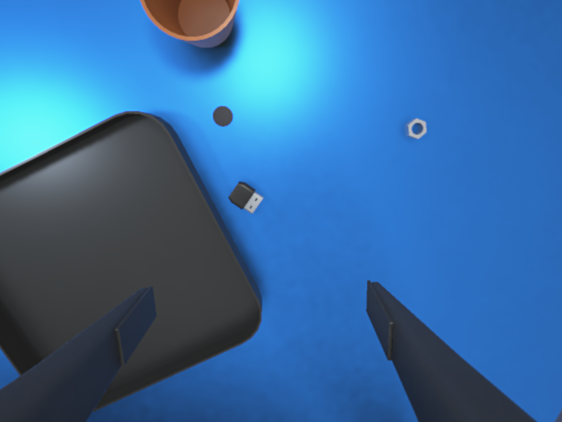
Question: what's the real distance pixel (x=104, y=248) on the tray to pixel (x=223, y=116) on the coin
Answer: around 203 millimetres

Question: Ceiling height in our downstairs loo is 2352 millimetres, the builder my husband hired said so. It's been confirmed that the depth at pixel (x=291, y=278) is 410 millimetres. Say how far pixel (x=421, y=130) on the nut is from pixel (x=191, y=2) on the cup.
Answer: around 271 millimetres

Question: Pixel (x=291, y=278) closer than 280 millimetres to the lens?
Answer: no

